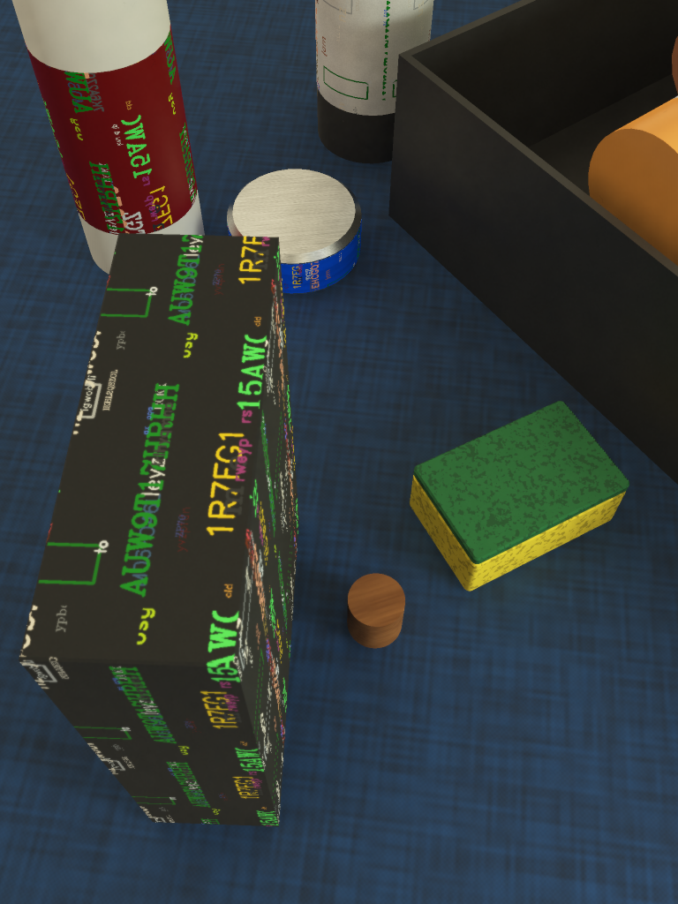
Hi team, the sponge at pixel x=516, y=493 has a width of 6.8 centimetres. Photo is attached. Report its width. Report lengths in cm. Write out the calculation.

Physical size = 6.8 cm (given)
There's nothing to calculate: the width is 6.8 cm.
